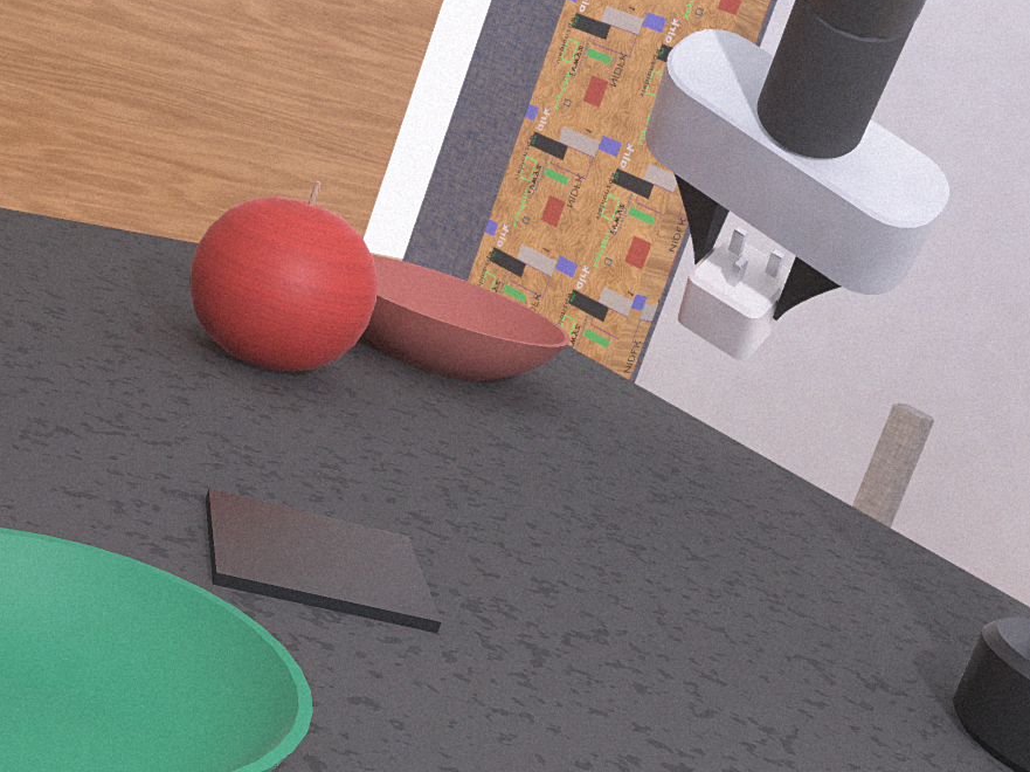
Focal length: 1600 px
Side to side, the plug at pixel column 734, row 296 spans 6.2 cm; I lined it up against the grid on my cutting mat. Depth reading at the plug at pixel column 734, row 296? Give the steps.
Physical size ≈ 6.2 cm (as stated)
Edges: (695, 265), (780, 319)
Apparent size = √((780 - 695)² + (319 - 265)²) = 101 px
Distance = focal length · physical size / apparent size = 1600 · 6.2 / 101 = 98.2 cm
